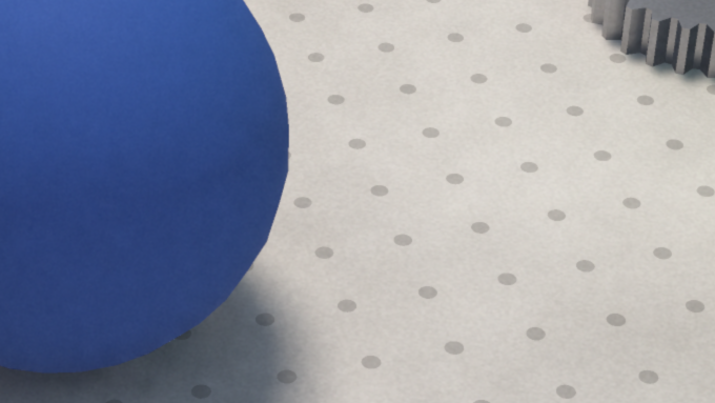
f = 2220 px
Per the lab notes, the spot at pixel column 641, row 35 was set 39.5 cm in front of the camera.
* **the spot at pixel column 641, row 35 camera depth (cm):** 39.5
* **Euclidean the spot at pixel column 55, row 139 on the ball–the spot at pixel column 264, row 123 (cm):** 3.3
